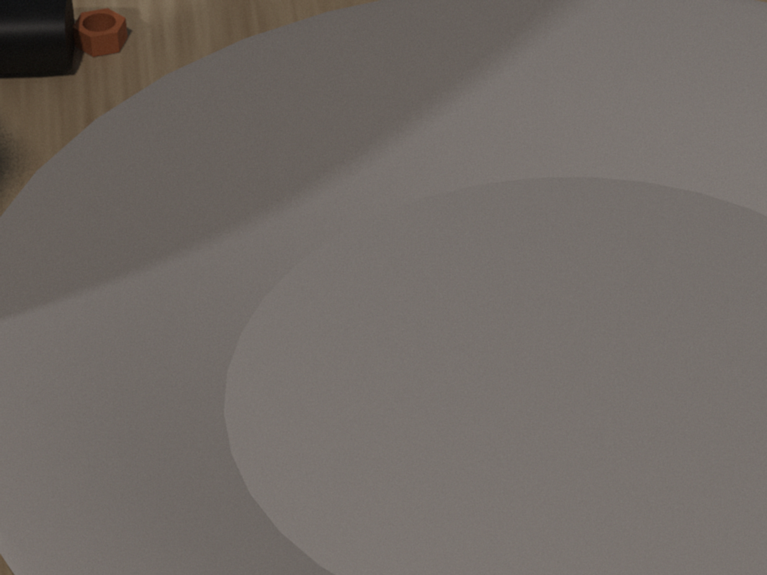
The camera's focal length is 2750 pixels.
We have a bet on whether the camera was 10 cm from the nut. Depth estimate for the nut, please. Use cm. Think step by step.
Physical span ≈ 1.1 cm
Edges: (74, 36), (126, 28)
Span in pixels = sqrt((126 - 74)^2 + (36 - 28)^2) = 53 px
Depth = focal length * physical span / span in pixels = 2750 * 1.1 / 53 = 57.1 cm
